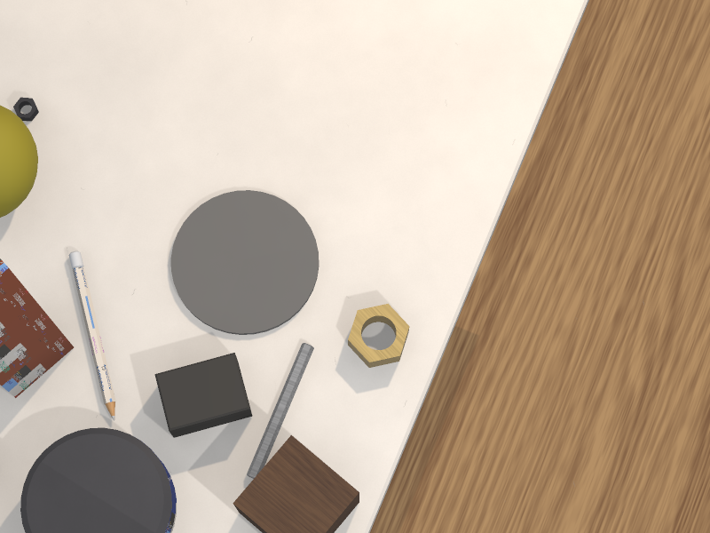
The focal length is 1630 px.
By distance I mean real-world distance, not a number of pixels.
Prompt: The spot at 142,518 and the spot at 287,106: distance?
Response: Approximately 10.6 inches.

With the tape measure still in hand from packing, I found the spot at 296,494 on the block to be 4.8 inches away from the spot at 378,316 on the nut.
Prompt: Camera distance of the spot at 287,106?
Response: Approximately 39.5 inches.

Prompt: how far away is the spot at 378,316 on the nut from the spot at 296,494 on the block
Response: 4.8 inches.

